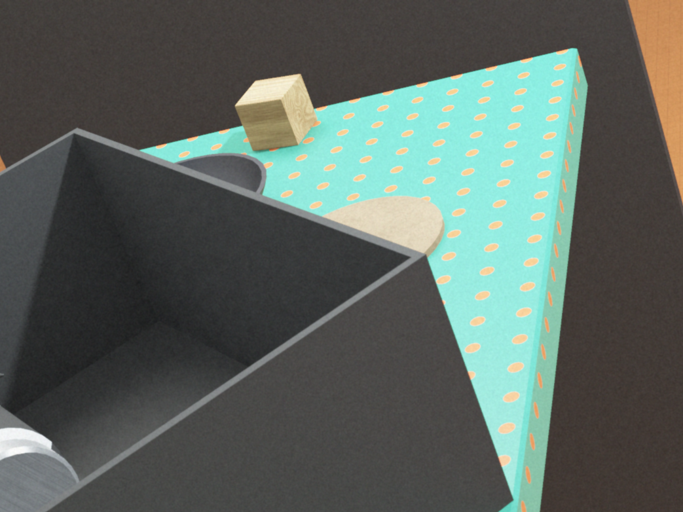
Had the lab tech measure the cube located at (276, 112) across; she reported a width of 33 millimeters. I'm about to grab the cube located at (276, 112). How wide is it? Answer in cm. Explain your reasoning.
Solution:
Real span ≈ 3.3 cm (your figure)
So the width is 3.3 cm.
